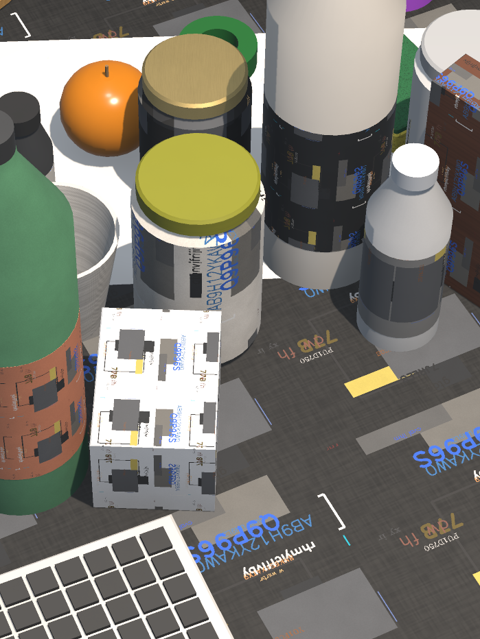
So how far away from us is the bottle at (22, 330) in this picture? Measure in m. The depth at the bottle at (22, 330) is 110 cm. 1.1 meters
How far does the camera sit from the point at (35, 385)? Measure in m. 1.14 meters
